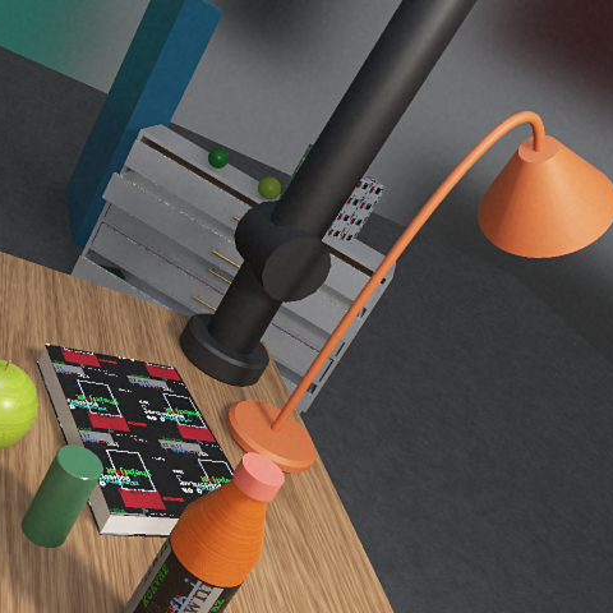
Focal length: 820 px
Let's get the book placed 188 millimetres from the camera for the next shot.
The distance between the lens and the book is 769 millimetres.
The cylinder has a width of 36 millimetres.
